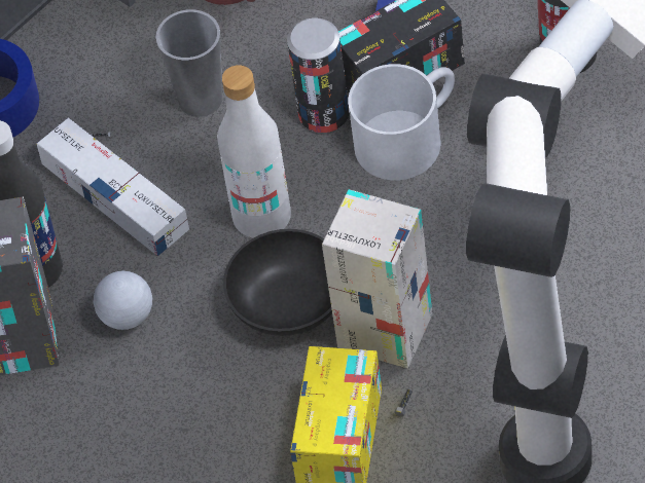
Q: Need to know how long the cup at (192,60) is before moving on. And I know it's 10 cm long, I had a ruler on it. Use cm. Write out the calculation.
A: Real span = 10.0 cm (as stated)
No estimate is needed, so the answer is 10.0 cm.
